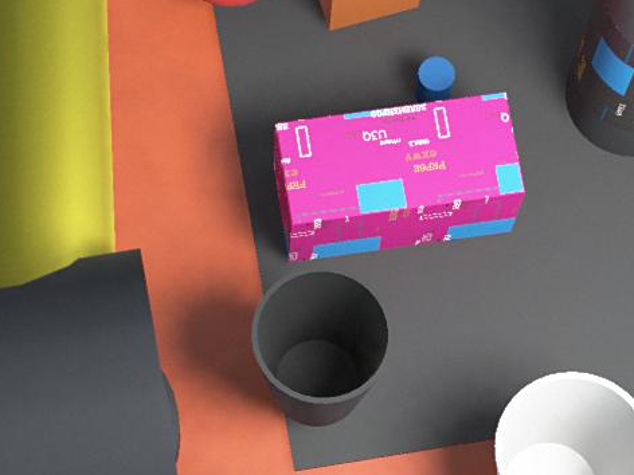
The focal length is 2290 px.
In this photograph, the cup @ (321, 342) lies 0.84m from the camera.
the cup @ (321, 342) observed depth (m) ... 0.84
